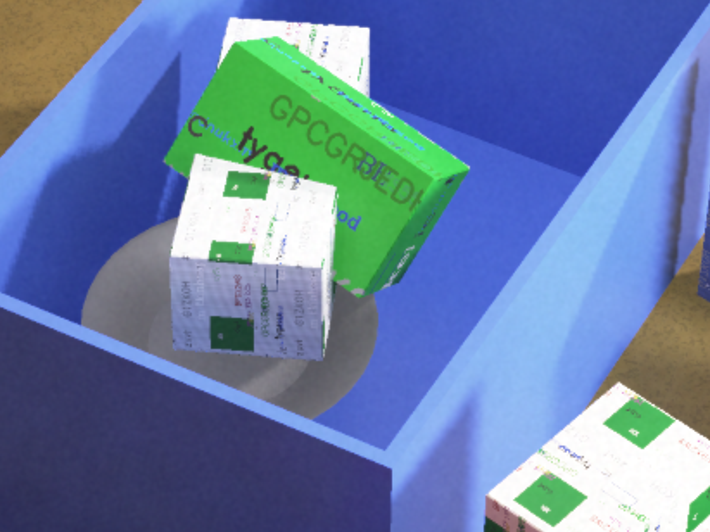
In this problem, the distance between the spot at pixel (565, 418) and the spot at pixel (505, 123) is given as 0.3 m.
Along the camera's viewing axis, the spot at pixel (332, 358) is 2.26 m out.
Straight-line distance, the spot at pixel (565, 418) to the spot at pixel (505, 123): 0.3 m.
